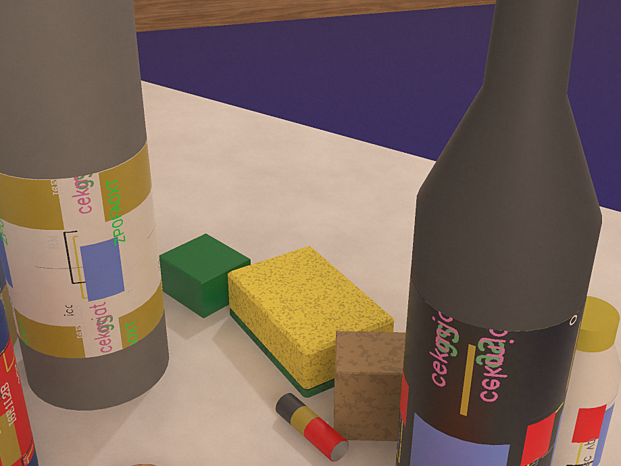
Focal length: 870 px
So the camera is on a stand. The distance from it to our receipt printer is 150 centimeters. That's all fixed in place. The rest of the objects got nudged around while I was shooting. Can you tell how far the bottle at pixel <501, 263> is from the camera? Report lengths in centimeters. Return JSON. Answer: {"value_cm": 32.9}
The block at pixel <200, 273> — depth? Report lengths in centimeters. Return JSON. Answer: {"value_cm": 59.2}
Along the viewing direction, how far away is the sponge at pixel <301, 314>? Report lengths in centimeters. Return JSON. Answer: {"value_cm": 54.4}
